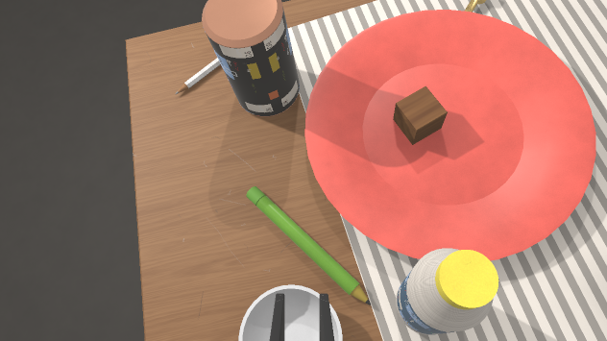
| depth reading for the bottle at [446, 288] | 0.235 m |
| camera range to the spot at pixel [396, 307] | 0.379 m |
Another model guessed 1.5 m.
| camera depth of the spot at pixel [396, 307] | 0.379 m |
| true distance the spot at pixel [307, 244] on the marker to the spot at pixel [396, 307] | 0.091 m |
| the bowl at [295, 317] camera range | 0.382 m |
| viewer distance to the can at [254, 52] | 0.356 m |
